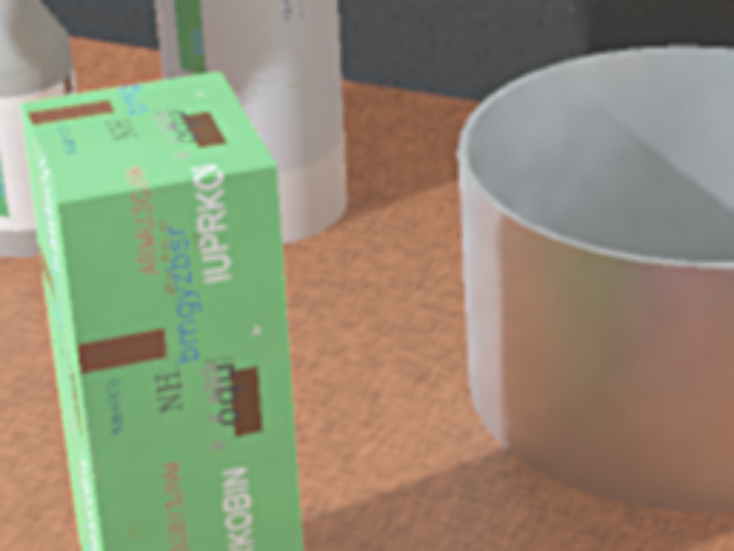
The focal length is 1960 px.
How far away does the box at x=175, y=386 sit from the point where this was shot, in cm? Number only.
62.8

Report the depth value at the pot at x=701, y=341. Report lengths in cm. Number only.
73.7

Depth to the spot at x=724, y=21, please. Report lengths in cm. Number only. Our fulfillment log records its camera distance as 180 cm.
180

